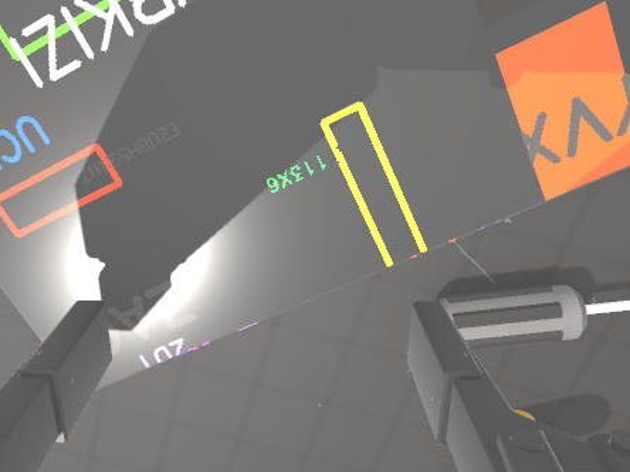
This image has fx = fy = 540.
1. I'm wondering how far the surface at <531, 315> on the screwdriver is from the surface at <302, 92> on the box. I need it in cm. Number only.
13.1
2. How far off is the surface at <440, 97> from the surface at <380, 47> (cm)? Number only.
1.7
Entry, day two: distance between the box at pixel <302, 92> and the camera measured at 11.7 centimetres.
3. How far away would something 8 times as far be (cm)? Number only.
93.6
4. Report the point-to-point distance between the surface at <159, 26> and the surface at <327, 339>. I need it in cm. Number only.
15.1
